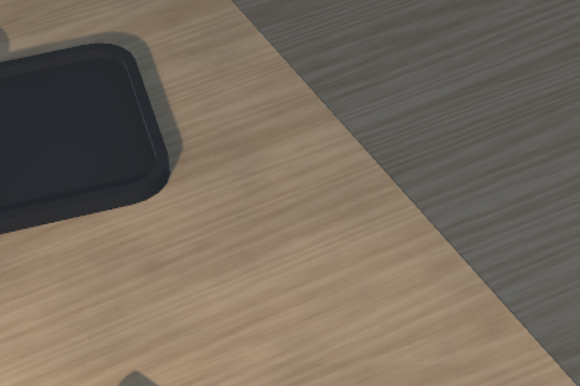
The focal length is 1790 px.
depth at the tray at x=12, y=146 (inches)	42.1
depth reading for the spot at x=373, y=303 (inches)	37.3
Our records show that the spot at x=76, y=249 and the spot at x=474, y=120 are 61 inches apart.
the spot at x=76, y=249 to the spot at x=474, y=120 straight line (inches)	61
